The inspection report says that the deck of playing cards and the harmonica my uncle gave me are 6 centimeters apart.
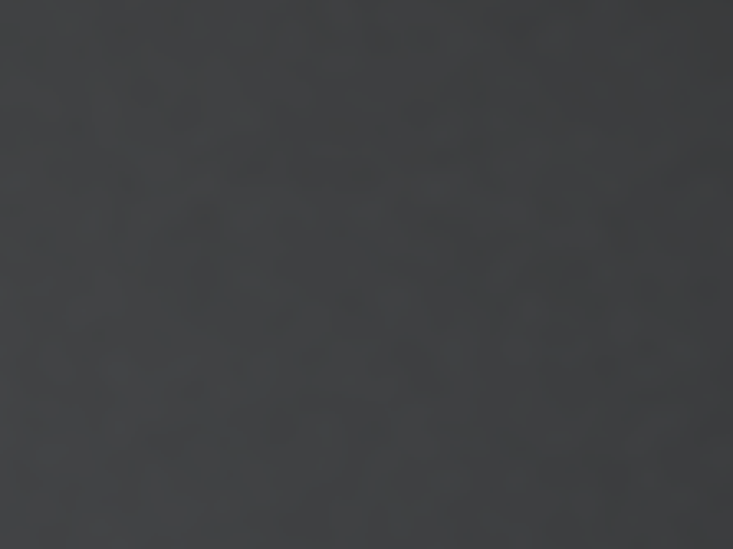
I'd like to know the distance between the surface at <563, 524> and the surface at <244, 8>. approximately 7.1 centimeters
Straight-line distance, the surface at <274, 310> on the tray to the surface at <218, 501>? approximately 2.2 centimeters
